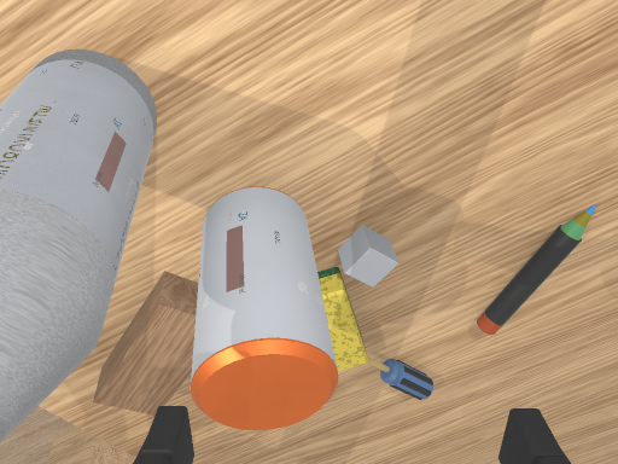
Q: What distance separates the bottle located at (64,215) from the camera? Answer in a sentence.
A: The range from the camera to the bottle located at (64,215) is 14 cm.
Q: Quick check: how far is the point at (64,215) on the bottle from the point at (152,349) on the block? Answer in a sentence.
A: A straight line from the point at (64,215) on the bottle to the point at (152,349) on the block would be 20.1 cm long.
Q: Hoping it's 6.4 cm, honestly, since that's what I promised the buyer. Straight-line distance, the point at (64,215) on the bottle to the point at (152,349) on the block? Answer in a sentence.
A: The direct distance between the point at (64,215) on the bottle and the point at (152,349) on the block works out to 20.1 cm.
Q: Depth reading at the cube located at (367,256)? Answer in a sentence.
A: The z-distance from the camera to the cube located at (367,256) is 29.8 cm.
